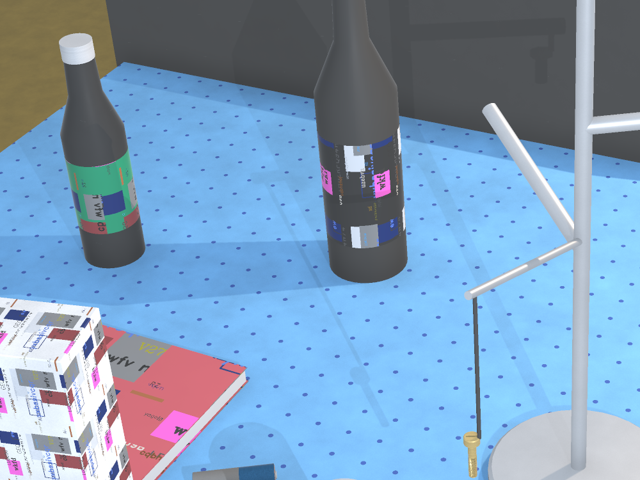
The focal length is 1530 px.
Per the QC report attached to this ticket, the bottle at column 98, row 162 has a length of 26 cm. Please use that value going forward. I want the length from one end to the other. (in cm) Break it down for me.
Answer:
Physical size ≈ 26.0 cm (from the question)
There's nothing to calculate: the length is 26.0 cm.
